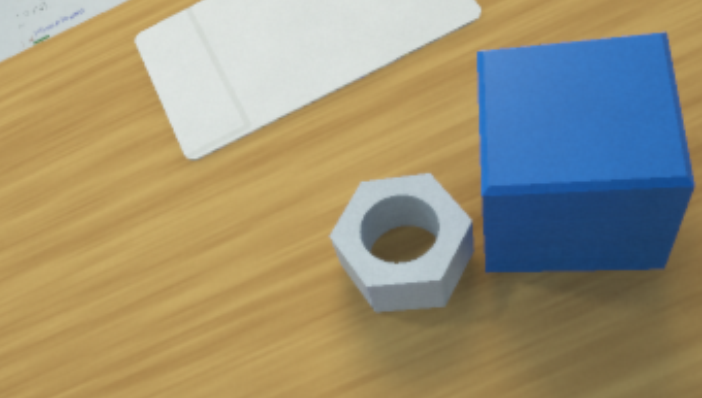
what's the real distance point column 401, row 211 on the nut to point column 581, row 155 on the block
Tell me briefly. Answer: I'd say 4.5 cm.
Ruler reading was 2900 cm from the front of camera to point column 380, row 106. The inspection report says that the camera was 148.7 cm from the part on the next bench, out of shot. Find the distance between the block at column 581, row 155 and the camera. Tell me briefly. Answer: 14.8 cm, roughly.
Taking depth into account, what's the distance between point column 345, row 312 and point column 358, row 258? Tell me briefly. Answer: Looks like 1.6 cm.
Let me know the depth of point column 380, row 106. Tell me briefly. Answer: I think there's been a mix-up: it looks like 20.5 cm, not 2900 cm.
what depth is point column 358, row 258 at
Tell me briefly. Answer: 16.8 cm.
